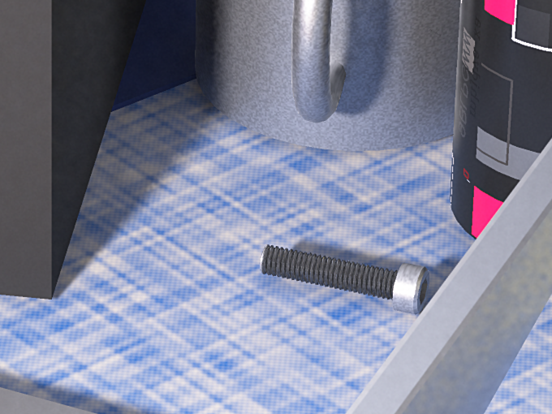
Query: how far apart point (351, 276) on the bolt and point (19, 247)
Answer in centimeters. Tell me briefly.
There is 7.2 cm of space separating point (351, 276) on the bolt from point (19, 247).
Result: I'll go with the given 7.2 cm.
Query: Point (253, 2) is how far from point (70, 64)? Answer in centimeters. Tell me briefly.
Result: Straight line: 6.4 cm.
